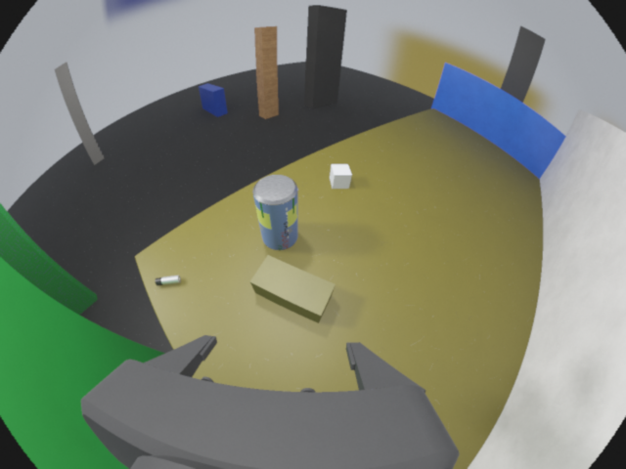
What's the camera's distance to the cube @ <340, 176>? 47.8 cm
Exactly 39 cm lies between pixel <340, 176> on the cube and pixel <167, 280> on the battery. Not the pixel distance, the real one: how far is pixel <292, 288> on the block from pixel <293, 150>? 155.9 cm
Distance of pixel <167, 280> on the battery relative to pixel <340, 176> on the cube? 39 cm
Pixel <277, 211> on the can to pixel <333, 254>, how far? 13.4 cm
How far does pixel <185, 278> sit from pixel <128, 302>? 95.2 cm
